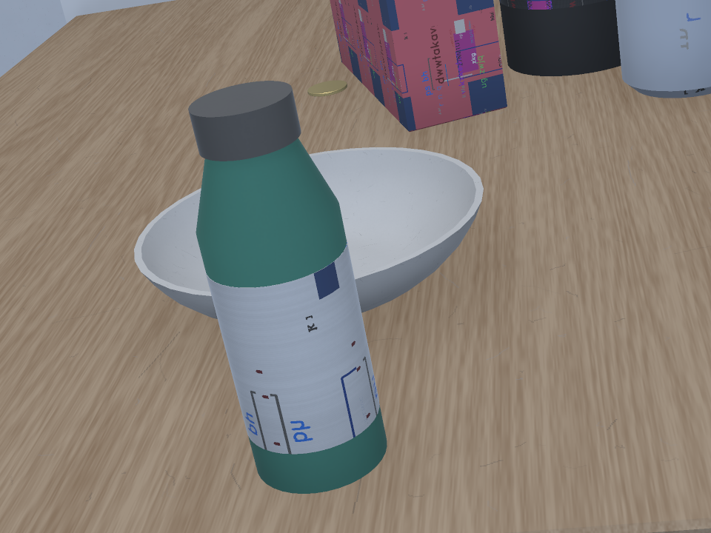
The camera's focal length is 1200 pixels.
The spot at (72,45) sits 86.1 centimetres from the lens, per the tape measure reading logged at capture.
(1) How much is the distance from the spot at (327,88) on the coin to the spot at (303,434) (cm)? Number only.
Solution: 36.2
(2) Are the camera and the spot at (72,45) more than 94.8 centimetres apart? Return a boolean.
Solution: False
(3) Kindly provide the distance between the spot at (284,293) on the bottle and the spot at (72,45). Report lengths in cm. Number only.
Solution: 62.2
